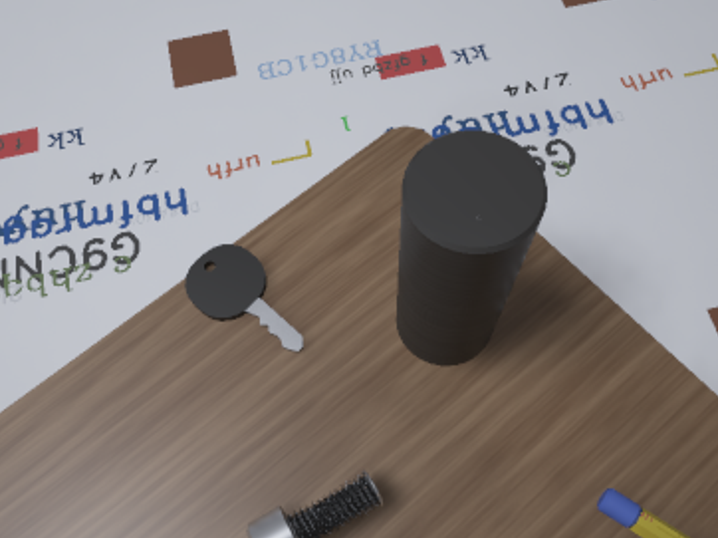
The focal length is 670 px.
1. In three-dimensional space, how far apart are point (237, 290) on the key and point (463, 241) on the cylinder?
4.2 inches
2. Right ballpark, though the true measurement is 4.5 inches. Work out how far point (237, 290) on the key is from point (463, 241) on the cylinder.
4.5 inches
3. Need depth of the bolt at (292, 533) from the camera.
7.7 inches
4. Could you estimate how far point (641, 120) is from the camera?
10.9 inches
